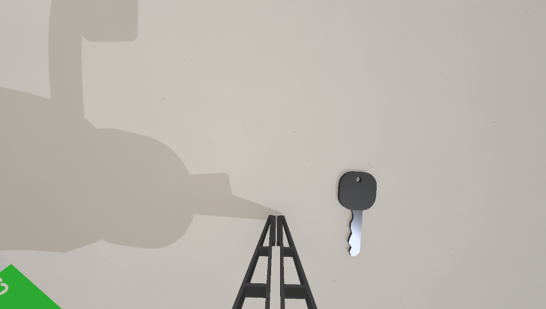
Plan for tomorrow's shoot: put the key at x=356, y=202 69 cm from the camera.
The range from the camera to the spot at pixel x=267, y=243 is 14.8 cm.
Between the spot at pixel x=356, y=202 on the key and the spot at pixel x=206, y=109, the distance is 11.8 cm.
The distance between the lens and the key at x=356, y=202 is 15 cm.
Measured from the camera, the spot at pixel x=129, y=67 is 13.6 cm away.
